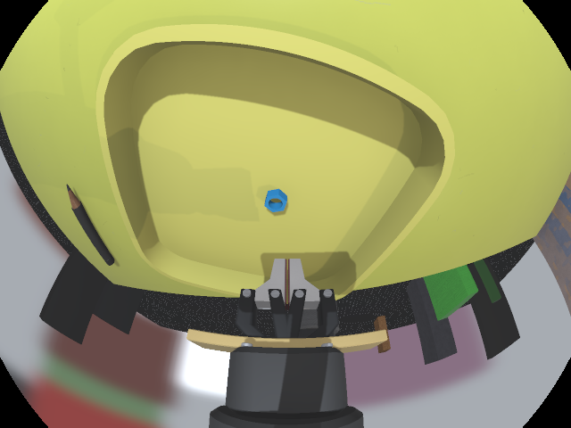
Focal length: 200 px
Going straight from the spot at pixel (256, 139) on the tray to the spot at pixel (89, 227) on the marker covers 0.229 m.
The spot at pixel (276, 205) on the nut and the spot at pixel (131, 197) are 0.106 m apart.
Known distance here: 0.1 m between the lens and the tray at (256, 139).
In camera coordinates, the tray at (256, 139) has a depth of 0.1 m.
